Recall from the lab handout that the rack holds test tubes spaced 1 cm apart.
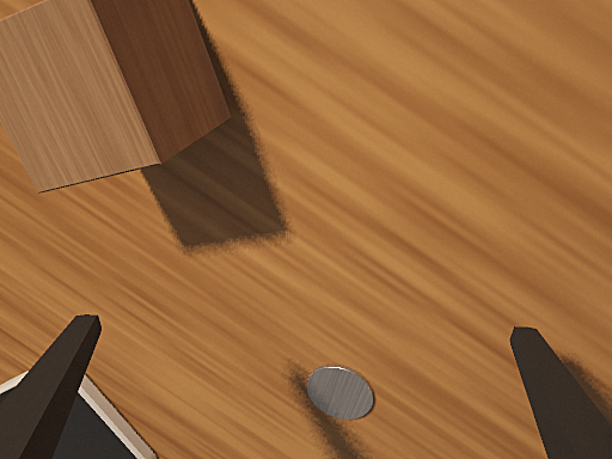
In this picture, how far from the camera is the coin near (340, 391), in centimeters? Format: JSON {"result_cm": 20}
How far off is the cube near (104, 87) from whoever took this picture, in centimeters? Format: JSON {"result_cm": 12.4}
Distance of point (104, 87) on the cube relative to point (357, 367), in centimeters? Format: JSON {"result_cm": 12.6}
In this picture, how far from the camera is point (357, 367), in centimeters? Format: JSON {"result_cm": 19.4}
